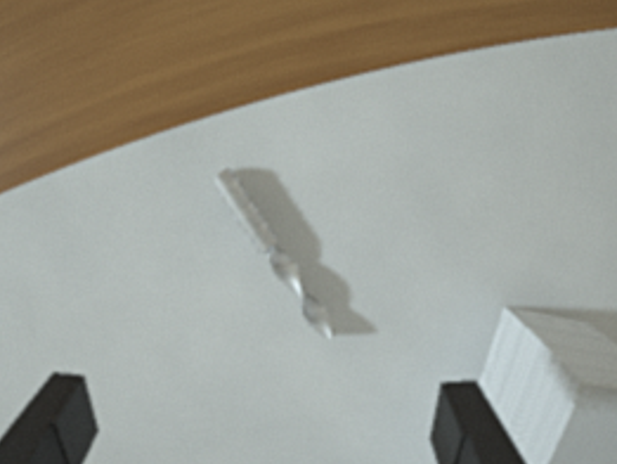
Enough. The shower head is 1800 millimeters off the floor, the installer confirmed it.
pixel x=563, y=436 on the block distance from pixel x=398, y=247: 90 millimeters.
